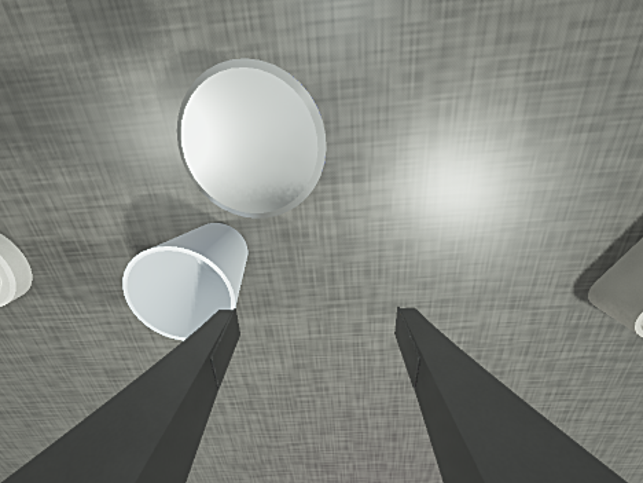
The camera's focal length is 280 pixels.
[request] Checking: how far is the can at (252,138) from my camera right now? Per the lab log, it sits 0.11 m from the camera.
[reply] 0.11 m
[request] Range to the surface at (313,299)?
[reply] 0.247 m
